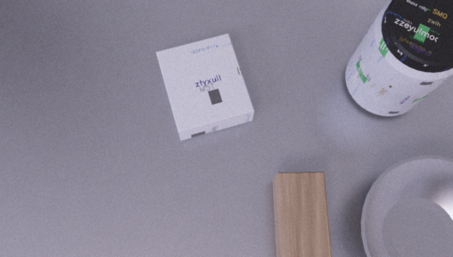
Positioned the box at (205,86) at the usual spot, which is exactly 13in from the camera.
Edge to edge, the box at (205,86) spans 2in.
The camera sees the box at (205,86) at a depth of 13in.
